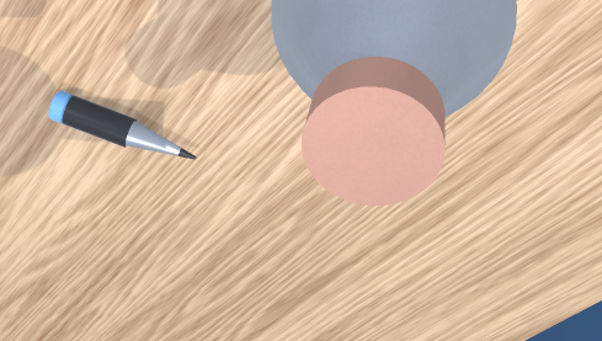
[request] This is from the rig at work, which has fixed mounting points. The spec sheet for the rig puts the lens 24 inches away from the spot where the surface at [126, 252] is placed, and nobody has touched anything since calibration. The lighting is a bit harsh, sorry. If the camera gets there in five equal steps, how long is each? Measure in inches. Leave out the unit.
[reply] 4.8
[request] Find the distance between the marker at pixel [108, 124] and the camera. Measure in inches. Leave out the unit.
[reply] 19.9
